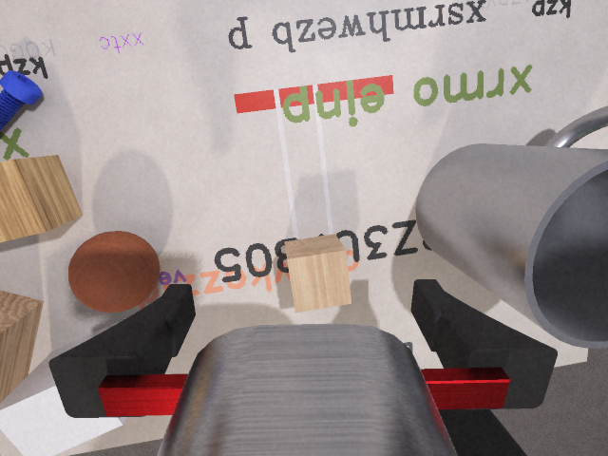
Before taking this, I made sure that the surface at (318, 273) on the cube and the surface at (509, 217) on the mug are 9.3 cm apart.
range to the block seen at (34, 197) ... 16.4 cm
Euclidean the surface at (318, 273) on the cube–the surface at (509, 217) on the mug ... 9.3 cm
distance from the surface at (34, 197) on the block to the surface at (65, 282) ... 6.6 cm
